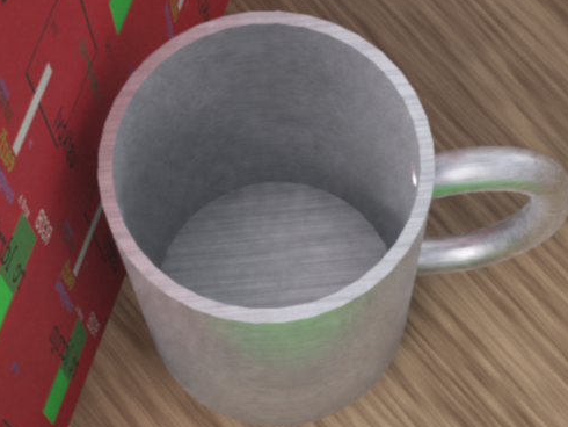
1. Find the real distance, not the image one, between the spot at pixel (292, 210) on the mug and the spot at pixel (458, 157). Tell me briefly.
Somewhere around 92 mm.
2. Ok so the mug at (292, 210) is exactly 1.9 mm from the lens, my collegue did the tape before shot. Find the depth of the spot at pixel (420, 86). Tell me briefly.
Around 425 mm.
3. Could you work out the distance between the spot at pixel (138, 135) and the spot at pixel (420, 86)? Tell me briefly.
I get 118 mm.
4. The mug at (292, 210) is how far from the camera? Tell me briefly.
1.9 mm can't be right. It looks like about 408 mm.
